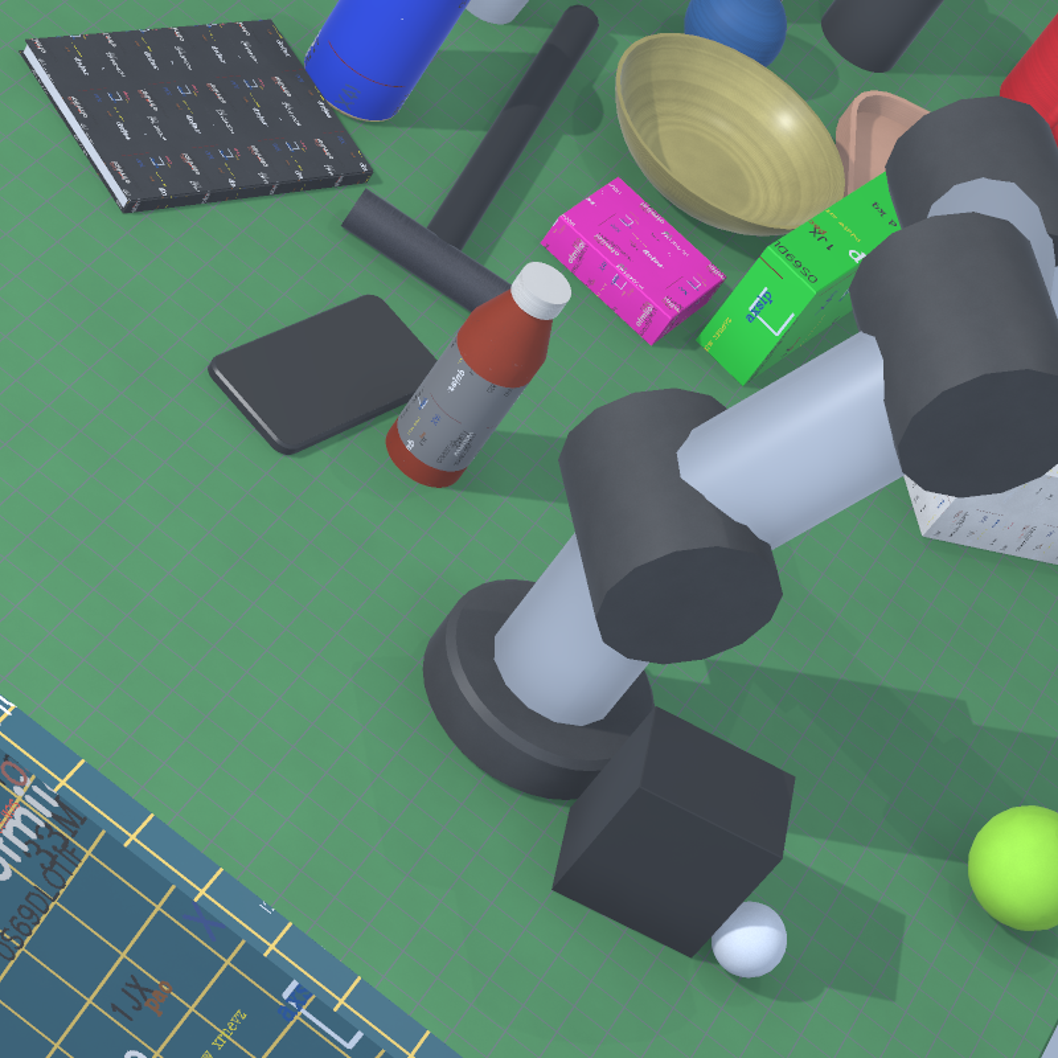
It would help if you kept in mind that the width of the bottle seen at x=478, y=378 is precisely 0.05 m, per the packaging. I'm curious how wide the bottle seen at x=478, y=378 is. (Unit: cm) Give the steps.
Physical size = 5.0 cm, as given
No estimate is needed, so the answer is 5.0 cm.
